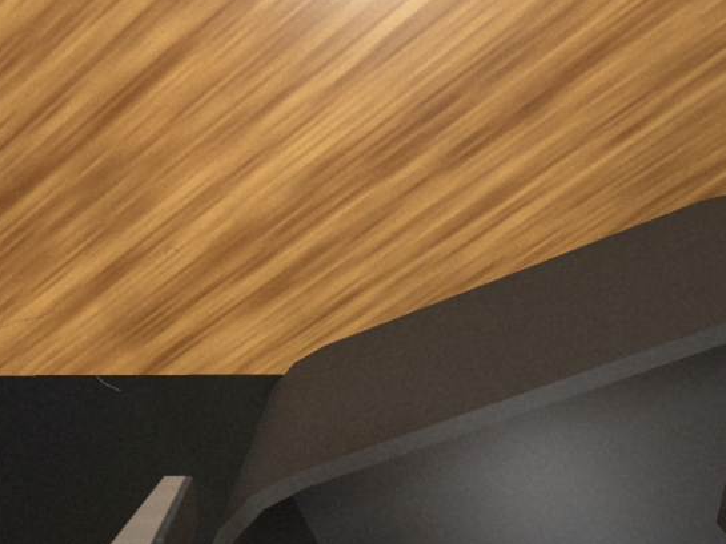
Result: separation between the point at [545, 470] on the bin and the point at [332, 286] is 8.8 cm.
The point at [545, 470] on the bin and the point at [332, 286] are 8.8 cm apart.
